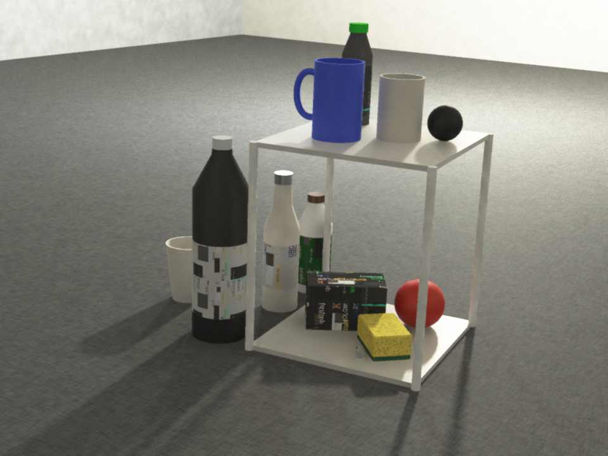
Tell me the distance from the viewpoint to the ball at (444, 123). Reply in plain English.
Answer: Maybe 1.4 metres.
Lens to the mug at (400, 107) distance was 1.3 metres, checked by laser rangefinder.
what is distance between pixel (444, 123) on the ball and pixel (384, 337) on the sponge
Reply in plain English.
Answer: I get 0.3 metres.
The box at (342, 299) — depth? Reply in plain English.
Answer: That's 1.42 metres.
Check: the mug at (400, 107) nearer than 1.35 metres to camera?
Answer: Yes.
